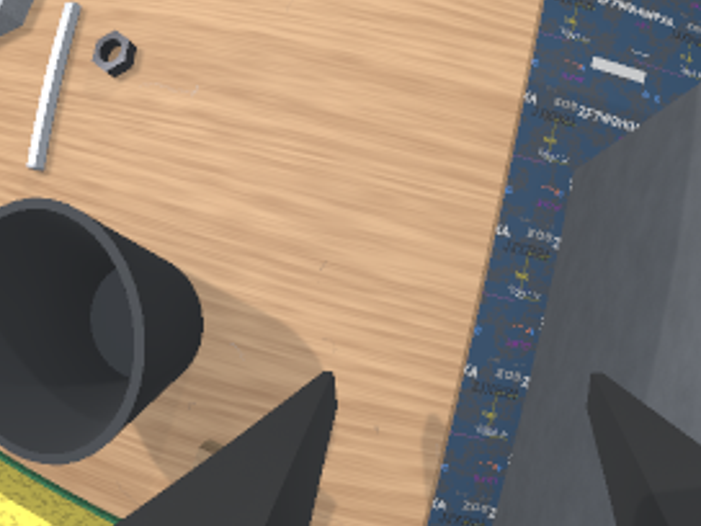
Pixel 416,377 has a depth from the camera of 20.8 centimeters.
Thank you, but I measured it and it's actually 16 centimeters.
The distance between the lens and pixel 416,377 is 16 centimeters.
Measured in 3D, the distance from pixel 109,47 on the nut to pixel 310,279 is 10 centimeters.
